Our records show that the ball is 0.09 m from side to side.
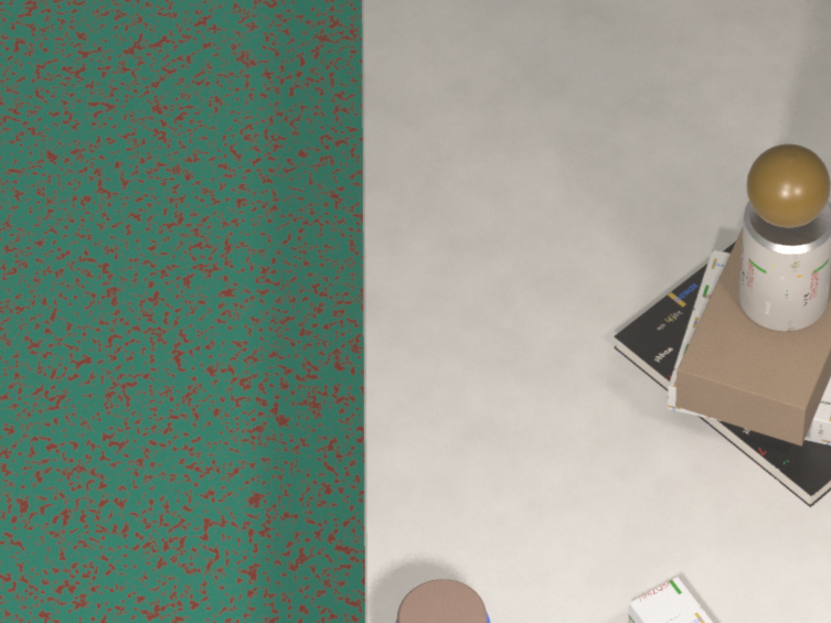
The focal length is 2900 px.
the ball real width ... 0.09 m
